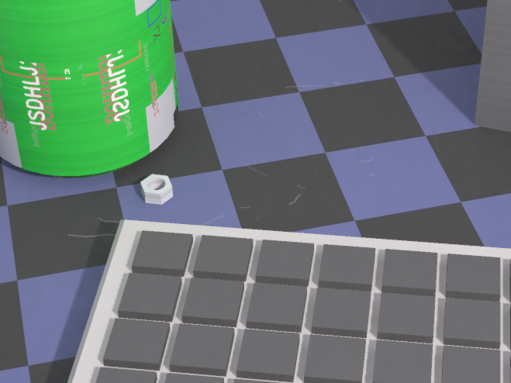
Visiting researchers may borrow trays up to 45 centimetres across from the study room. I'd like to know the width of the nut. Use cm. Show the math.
Depth ~ 44.0 cm
Edge pixels: (141, 191), (171, 187)
Span in pixels = sqrt((171 - 141)**2 + (191 - 187)**2) = 30 px
Focal length ~ 1300 px
Real span = depth * span in pixels / focal length = 44.0 * 30 / 1300 = 1.0 cm
